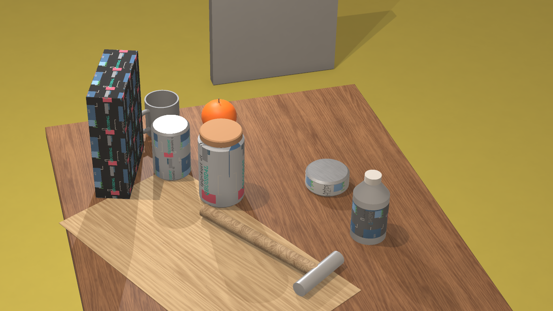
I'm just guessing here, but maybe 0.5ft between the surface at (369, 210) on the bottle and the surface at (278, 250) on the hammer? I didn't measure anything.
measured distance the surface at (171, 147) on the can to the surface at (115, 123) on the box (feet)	0.5
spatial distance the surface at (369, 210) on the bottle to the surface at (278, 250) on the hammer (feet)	0.6
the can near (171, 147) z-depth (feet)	6.4
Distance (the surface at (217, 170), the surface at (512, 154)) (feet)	5.3
